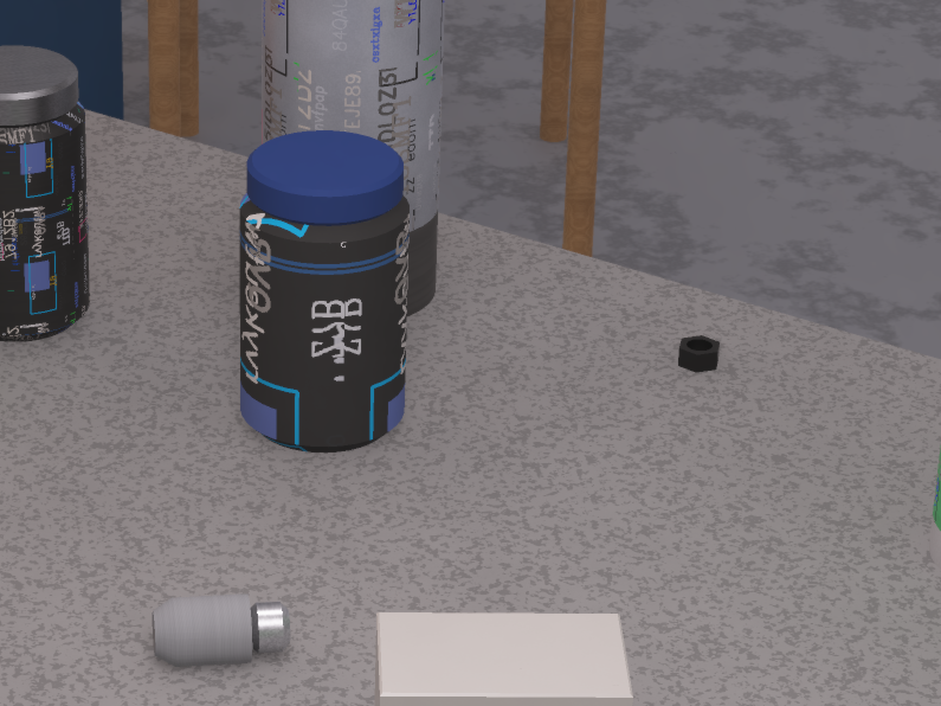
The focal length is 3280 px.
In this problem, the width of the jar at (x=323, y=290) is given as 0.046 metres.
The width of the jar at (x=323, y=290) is 0.046 metres.
